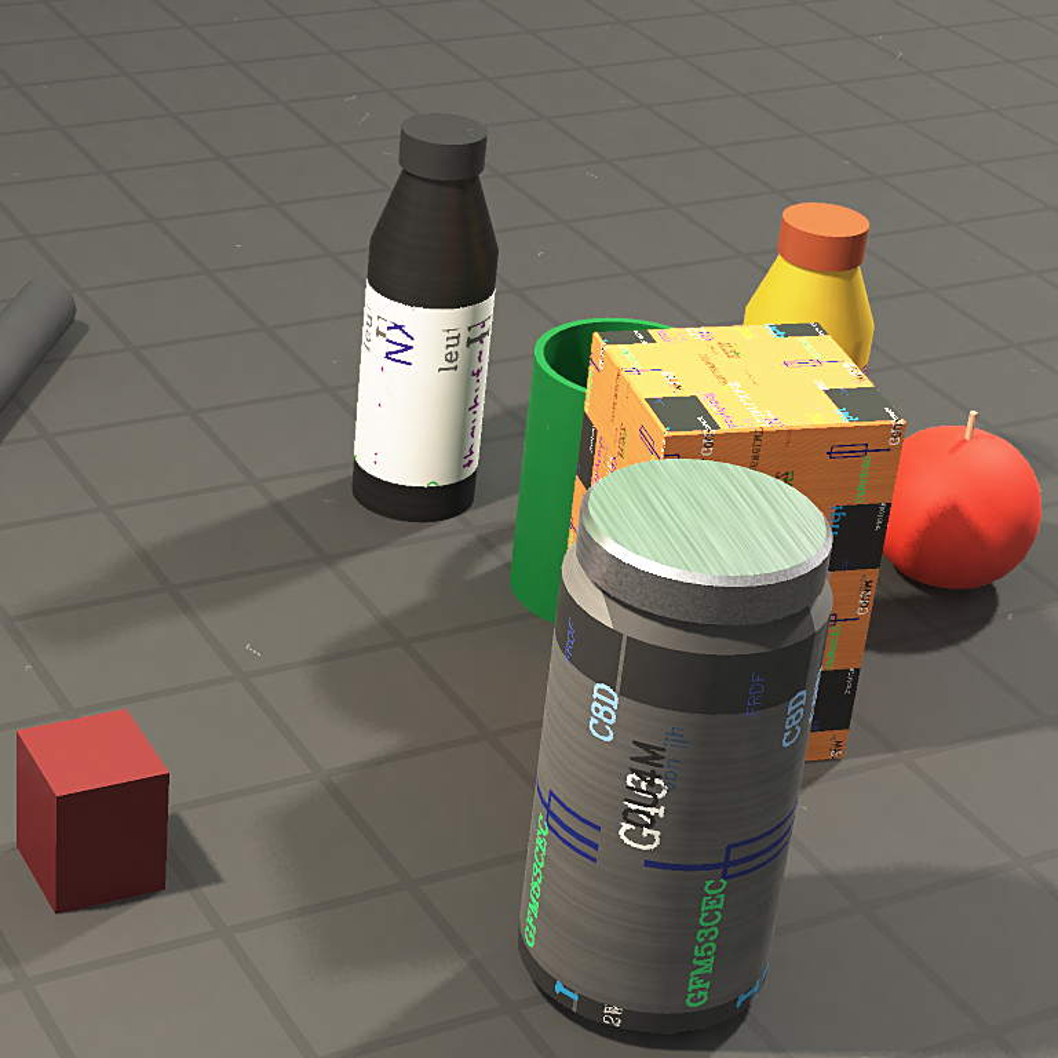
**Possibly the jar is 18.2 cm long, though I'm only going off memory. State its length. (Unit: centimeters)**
Approx. 15.6 cm

